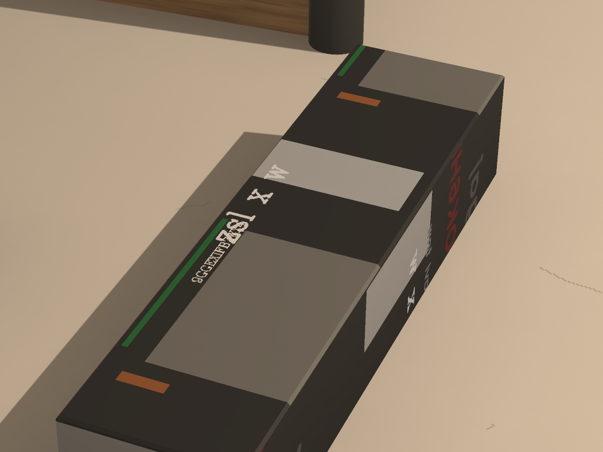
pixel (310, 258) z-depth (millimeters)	481
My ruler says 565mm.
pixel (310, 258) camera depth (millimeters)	565
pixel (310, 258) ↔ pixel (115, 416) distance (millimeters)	91
